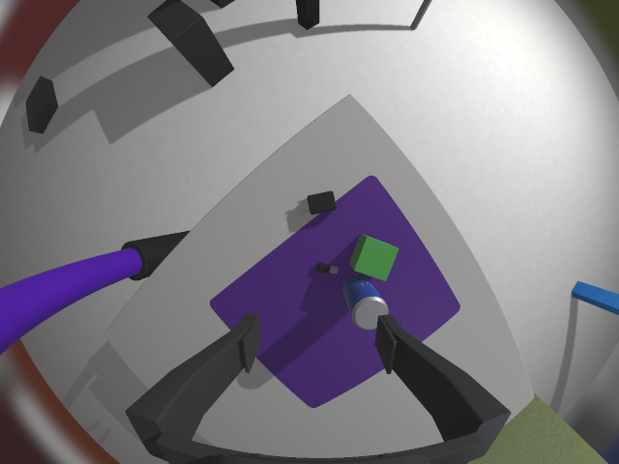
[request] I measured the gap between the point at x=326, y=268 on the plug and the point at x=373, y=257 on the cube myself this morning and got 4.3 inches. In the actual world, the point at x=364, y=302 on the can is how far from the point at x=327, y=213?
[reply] 8.5 inches
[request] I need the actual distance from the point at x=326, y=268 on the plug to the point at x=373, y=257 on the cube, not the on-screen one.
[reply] 4.3 inches
